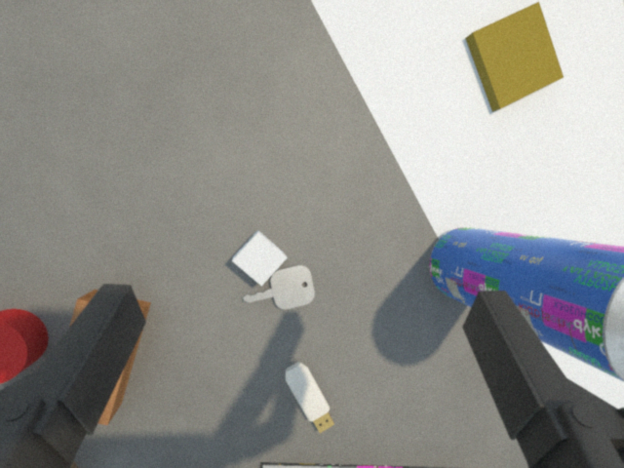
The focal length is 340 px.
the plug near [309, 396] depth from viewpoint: 237 mm
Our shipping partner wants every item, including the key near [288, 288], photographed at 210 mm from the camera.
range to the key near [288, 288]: 231 mm
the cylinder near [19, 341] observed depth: 191 mm
